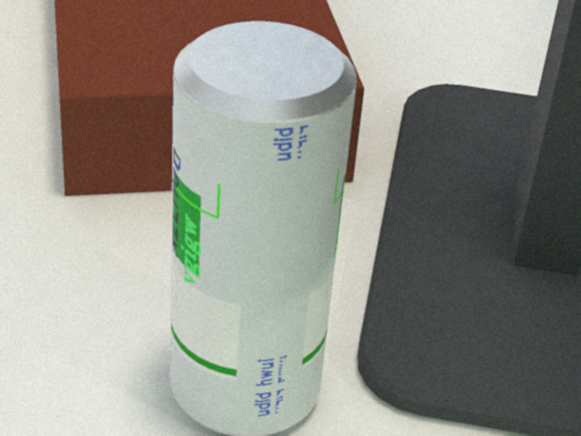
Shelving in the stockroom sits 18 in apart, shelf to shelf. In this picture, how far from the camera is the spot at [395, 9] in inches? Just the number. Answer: 26.4
